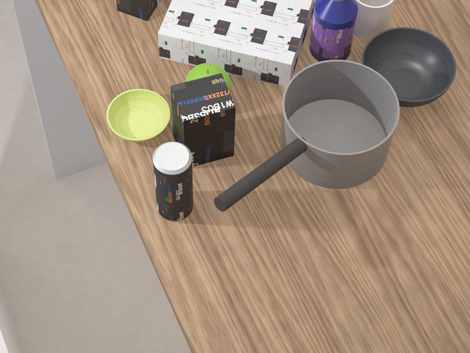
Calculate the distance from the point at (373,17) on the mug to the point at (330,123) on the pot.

0.19 m

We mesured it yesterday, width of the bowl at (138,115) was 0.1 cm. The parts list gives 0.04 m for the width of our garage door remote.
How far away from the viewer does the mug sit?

1.6 m

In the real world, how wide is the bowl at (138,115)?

I think there's been a mix-up: it looks like 0.1 m, not 0.1 cm.

